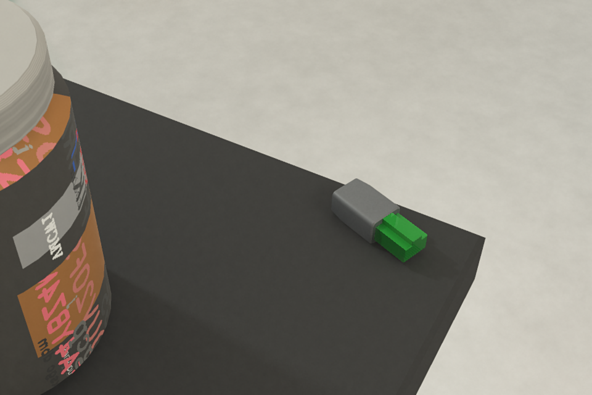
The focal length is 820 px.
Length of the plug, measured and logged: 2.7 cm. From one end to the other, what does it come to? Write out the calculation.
Physical span ≈ 2.7 cm (given)
No estimate is needed, so the answer is 2.7 cm.
